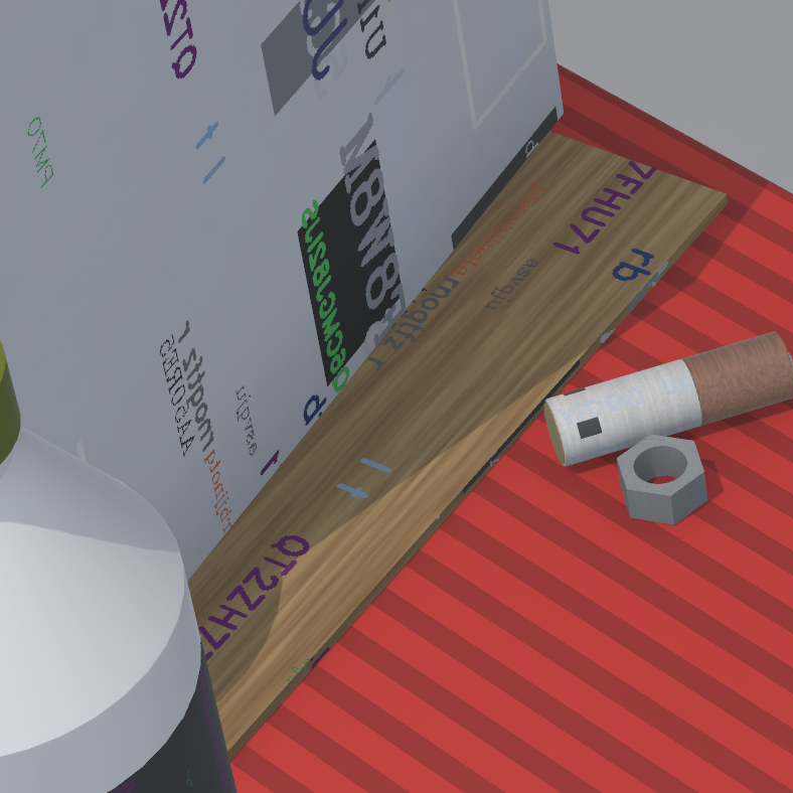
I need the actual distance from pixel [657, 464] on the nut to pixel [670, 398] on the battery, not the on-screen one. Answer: around 1.4cm
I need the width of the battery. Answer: around 1.4cm
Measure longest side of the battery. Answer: around 5.2cm
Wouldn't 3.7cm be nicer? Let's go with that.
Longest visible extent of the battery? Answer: around 5.2cm
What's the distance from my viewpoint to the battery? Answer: around 94.7cm
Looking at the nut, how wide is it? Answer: around 1.7cm
